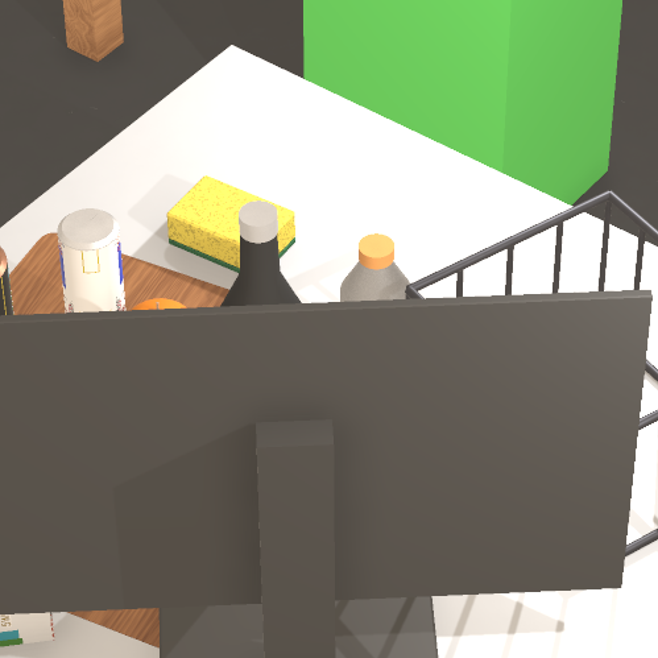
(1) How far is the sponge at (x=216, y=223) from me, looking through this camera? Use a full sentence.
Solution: Relative to the camera, the sponge at (x=216, y=223) sits at a depth of 8.1 feet.
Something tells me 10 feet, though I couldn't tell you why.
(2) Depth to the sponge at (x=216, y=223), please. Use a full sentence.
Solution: The z-distance from the camera to the sponge at (x=216, y=223) is 8.1 feet.
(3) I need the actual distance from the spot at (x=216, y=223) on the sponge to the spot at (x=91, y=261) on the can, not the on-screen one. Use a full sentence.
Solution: Between the spot at (x=216, y=223) on the sponge and the spot at (x=91, y=261) on the can, the distance is 0.6 feet.
